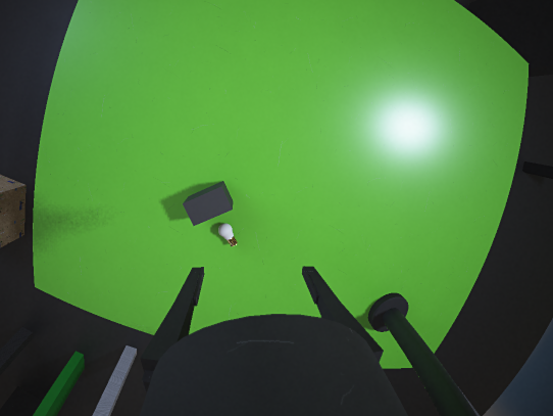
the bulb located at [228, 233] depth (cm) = 43.6
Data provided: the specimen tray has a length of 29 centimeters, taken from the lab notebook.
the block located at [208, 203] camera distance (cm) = 39
